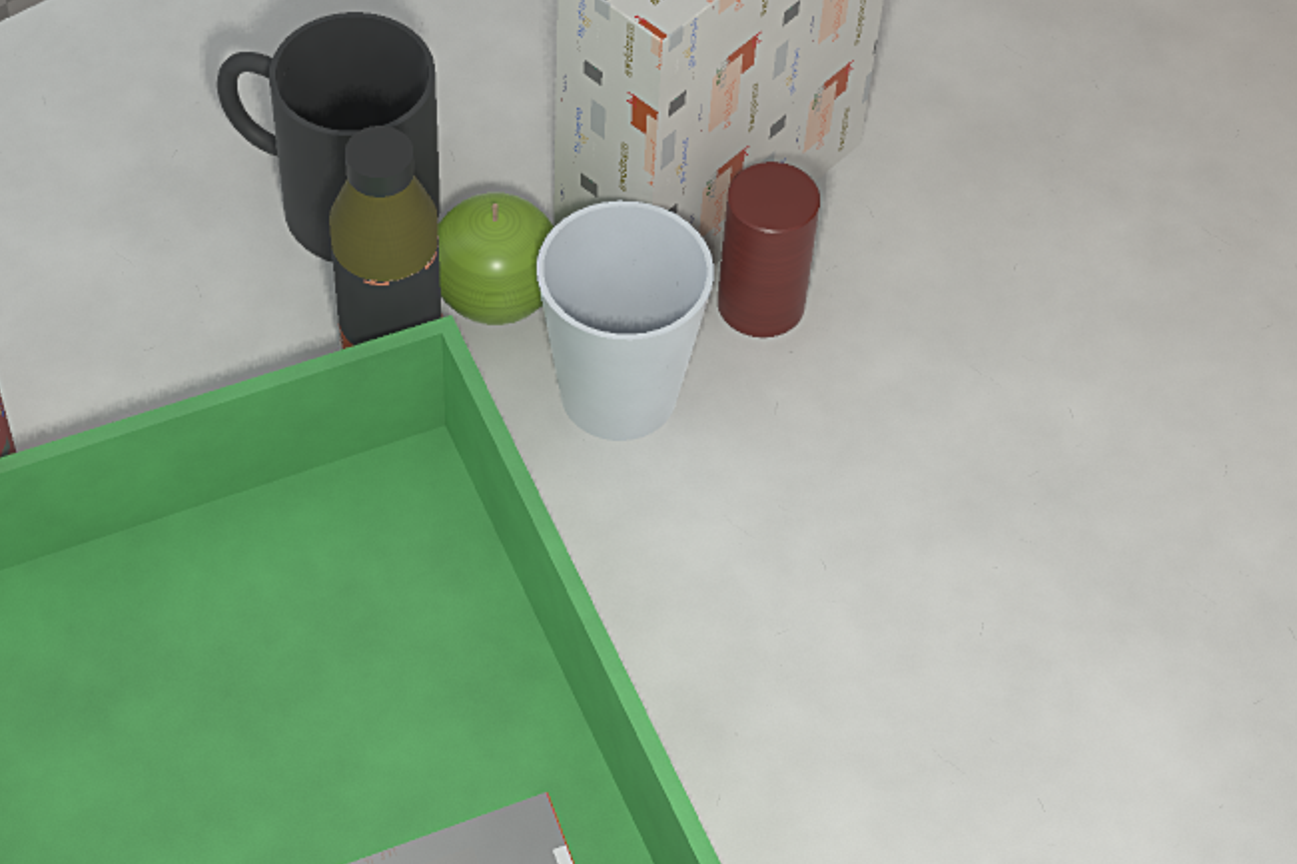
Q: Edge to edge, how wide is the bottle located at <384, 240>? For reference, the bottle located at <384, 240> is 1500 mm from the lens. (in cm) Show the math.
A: Depth: about 150.0 cm, as given
Endpoints: (332, 239), (438, 230)
Size in the image = sqrt((438 - 332)^2 + (239 - 230)^2) = 106 px
Focal length: about 2690 px
Physical size = depth * size in the image / focal length = 150.0 * 106 / 2690 = 5.9 cm
